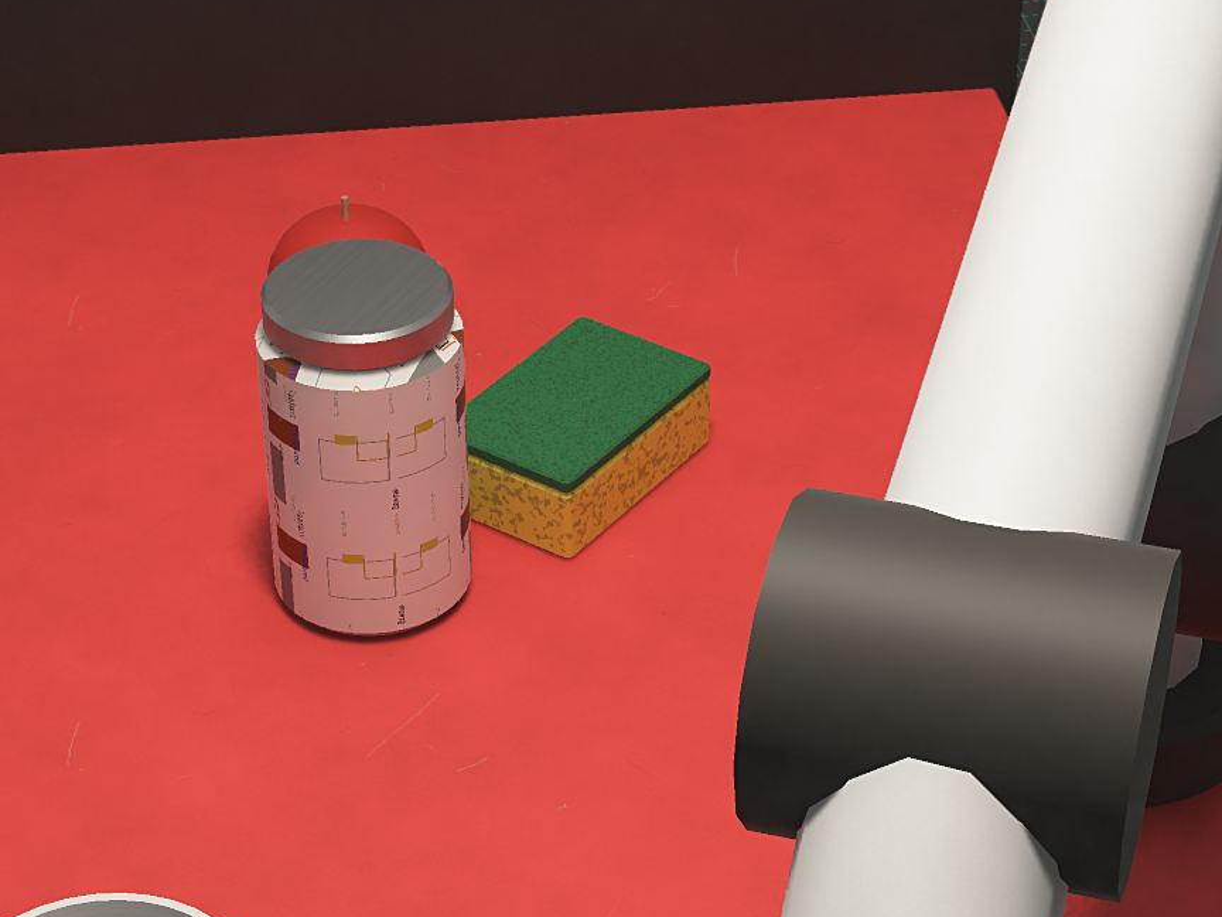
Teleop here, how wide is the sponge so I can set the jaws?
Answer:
74 mm.
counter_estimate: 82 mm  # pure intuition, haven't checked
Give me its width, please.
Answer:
74 mm.
